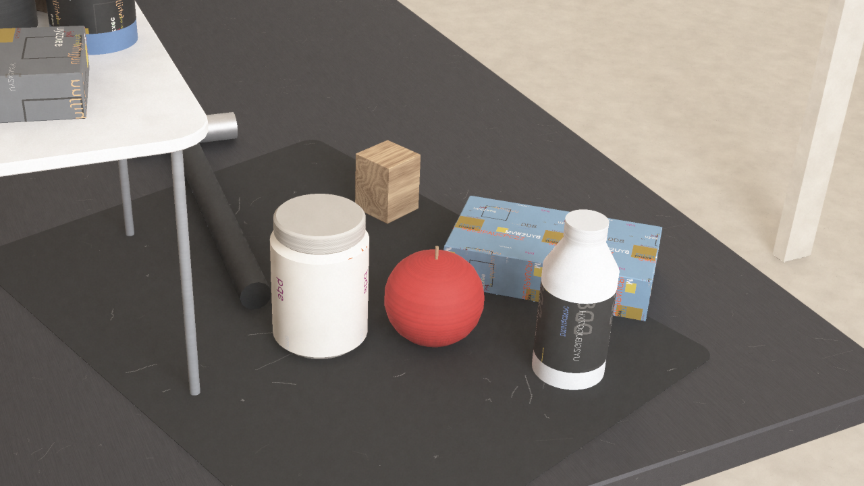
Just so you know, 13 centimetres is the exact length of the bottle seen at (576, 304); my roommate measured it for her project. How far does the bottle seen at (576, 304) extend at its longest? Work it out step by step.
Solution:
Physical size = 13.0 cm (given)
Answer: 13.0 cm
